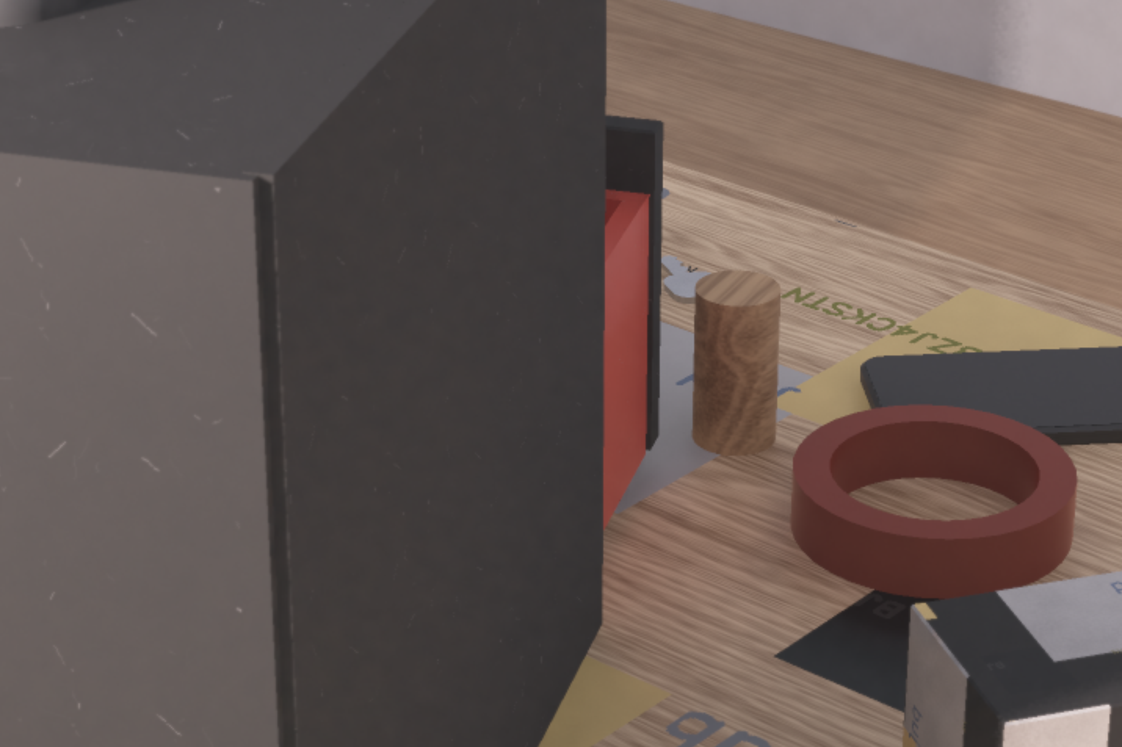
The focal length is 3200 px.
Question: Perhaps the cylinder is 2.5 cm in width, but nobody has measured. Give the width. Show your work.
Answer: Depth ≈ 120.6 cm
Edge pixels: (695, 362), (778, 364)
Size in pixels = sqrt((778 - 695)^2 + (364 - 362)^2) = 83 px
Real size = depth * size in pixels / focal length = 120.6 * 83 / 3200 = 3.1 cm
